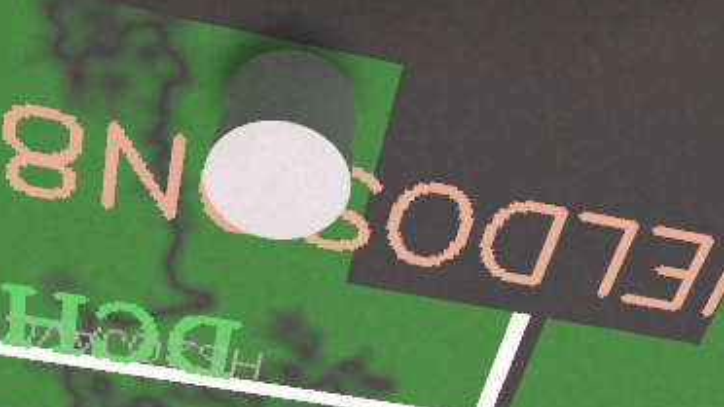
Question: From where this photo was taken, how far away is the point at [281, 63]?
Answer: Estimated at 16.3 centimeters.

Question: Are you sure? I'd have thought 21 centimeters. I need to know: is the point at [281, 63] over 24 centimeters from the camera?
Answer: no

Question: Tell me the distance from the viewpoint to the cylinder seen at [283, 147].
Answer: Close to 15.2 centimeters.

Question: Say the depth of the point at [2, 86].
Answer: Maybe 17.3 centimeters.

